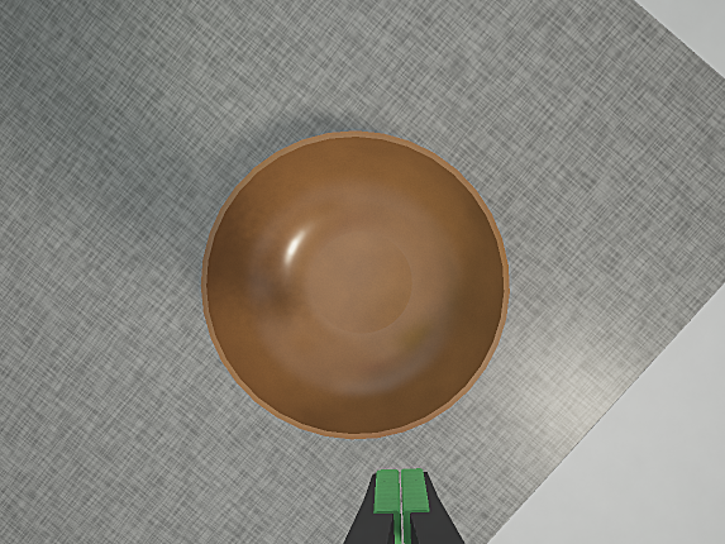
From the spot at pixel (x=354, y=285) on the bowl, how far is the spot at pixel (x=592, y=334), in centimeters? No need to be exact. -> Around 16 cm
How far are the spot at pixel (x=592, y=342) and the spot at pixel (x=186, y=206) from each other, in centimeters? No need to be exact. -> Around 28 cm
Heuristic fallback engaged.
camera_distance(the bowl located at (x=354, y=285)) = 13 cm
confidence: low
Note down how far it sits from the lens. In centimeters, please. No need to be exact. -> Around 27 cm
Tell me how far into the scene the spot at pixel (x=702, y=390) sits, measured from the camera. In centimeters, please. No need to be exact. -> Around 110 cm
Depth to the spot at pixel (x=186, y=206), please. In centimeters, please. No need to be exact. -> Around 28 cm
